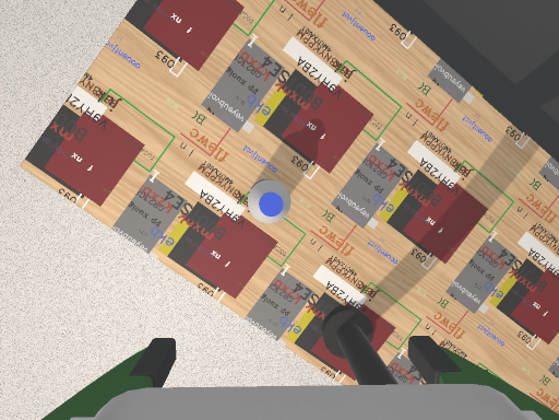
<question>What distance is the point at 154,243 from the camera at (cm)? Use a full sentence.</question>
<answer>The distance between the lens and the point at 154,243 is 54.3 cm.</answer>
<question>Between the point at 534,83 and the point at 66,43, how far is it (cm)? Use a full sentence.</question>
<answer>A straight line from the point at 66,43 to the point at 534,83 would be 151.3 cm long.</answer>
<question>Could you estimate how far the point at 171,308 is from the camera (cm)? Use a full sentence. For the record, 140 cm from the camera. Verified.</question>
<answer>Relative to the camera, the point at 171,308 sits at a depth of 140 cm.</answer>
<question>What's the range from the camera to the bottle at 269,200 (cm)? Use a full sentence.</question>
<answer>The bottle at 269,200 has a depth from the camera of 40.3 cm.</answer>
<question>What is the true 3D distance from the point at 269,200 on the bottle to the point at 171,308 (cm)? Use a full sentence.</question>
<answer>Going straight from the point at 269,200 on the bottle to the point at 171,308 covers 117.8 cm.</answer>
